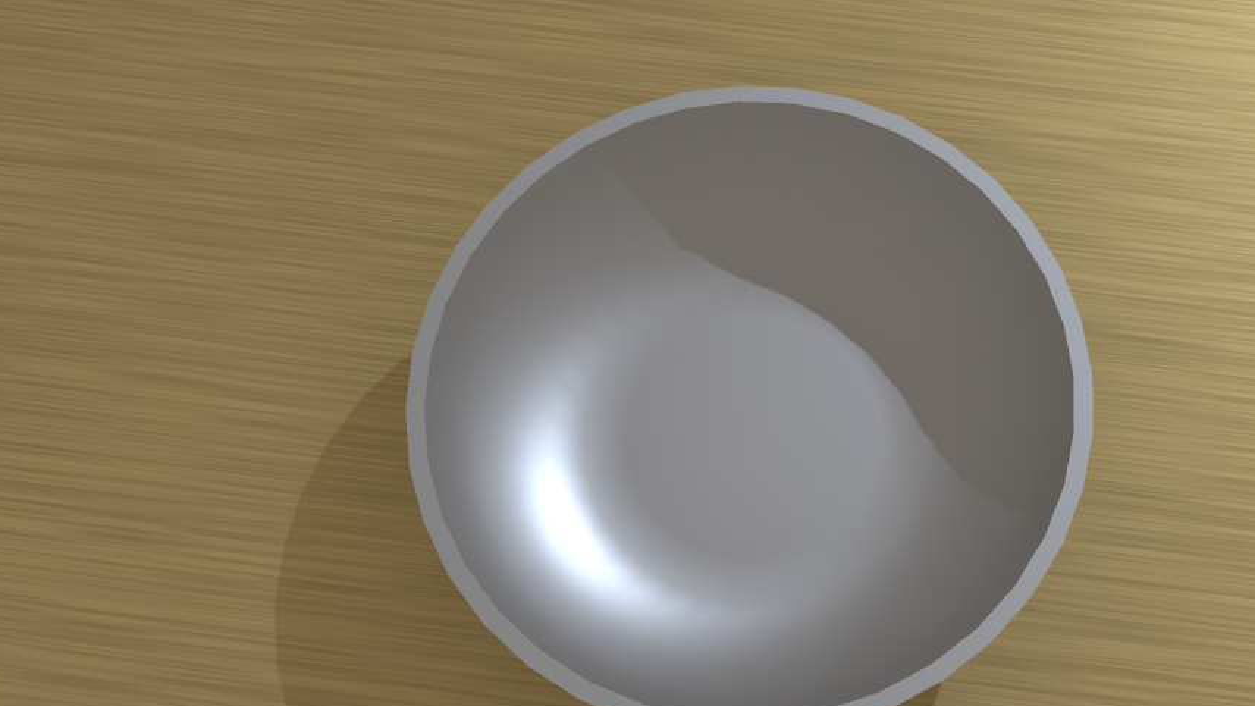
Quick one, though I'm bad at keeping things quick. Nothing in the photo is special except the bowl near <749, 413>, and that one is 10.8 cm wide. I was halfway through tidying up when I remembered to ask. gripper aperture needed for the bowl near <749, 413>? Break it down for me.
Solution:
True size ≈ 10.8 cm (as stated)
So the width is 10.8 cm.
